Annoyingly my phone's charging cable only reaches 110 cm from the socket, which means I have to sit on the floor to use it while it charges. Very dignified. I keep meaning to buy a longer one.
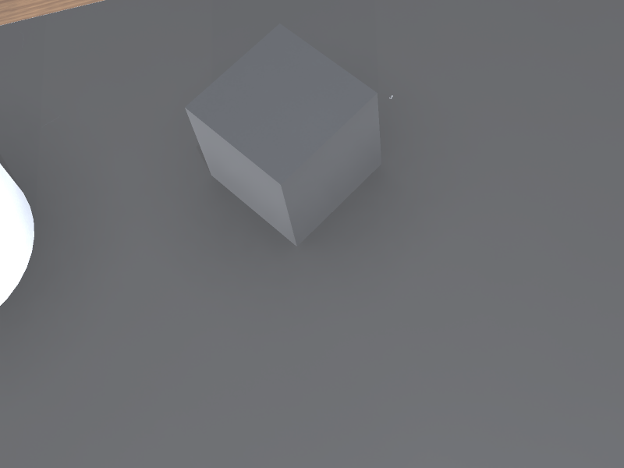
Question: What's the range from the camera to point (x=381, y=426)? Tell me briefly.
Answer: Somewhere near 29.8 cm.

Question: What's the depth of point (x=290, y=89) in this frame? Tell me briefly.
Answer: 30.5 cm or so.

